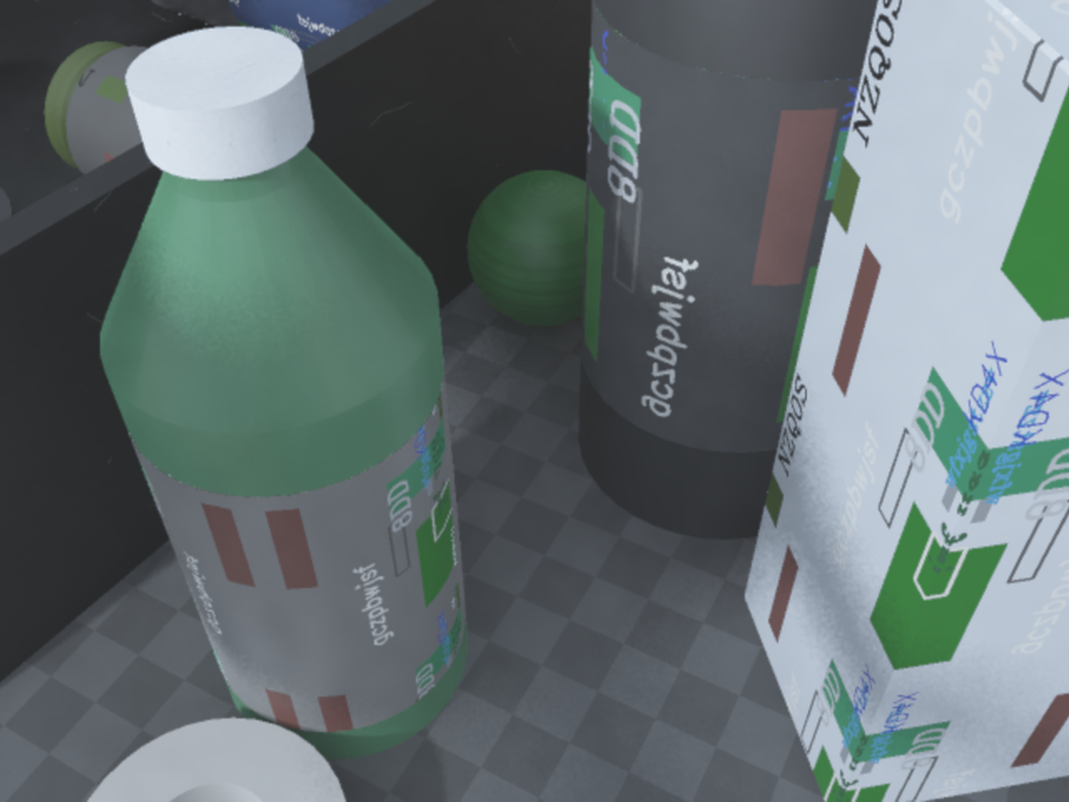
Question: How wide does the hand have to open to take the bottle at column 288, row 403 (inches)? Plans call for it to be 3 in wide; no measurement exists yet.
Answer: 2.6

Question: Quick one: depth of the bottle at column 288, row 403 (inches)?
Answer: 7.8

